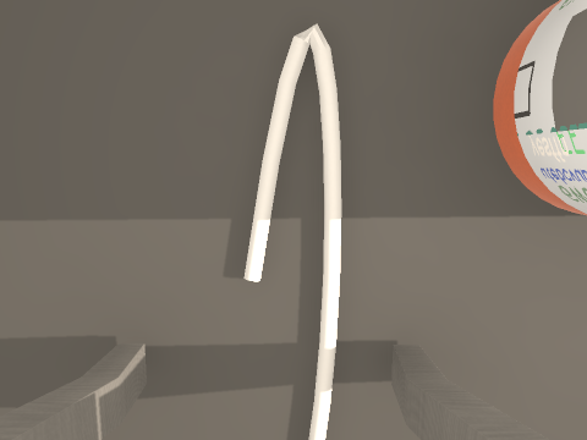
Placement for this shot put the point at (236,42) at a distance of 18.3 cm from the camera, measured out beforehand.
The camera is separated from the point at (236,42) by 18.3 cm.
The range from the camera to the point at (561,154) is 13.8 cm.
